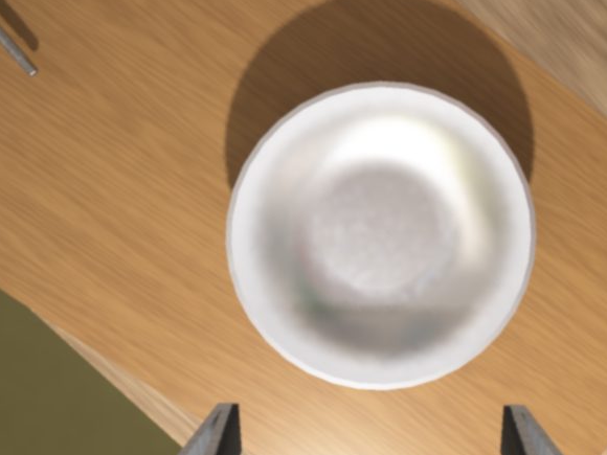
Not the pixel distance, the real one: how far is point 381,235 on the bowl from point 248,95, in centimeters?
10.9

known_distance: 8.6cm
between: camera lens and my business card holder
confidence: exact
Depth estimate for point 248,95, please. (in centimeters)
39.7

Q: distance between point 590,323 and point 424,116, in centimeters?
16.2

